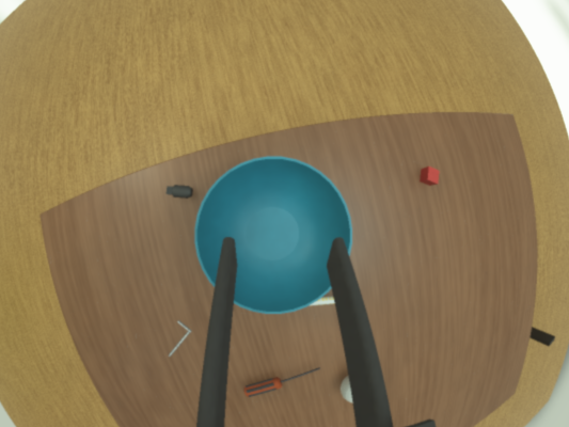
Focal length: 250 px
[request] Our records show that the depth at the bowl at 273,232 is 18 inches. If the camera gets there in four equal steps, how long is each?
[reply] 4.5 inches
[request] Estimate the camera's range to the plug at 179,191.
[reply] 16.9 inches
